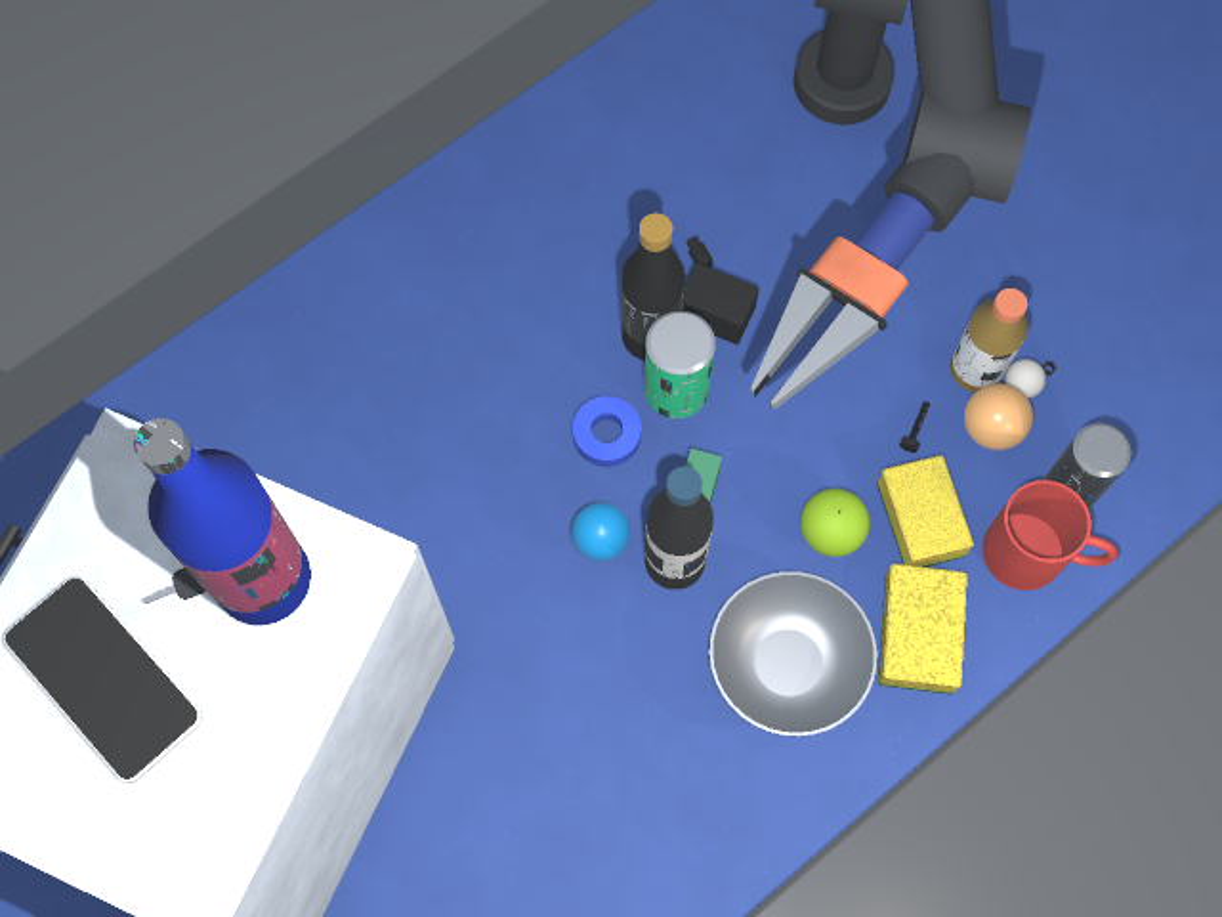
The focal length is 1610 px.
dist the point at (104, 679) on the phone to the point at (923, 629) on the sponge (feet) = 2.4
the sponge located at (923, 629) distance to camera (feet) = 5
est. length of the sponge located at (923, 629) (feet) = 0.4
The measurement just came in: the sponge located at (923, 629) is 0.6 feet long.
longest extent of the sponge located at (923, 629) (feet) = 0.6
